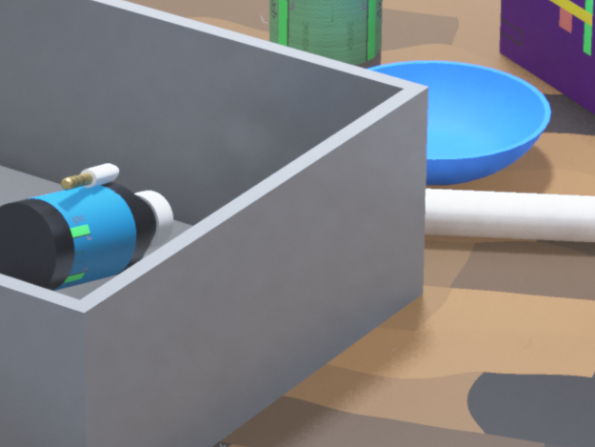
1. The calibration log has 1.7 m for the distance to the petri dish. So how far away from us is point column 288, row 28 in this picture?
2.37 m
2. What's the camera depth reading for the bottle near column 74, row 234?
2.08 m
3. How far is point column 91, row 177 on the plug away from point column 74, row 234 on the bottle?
0.04 m
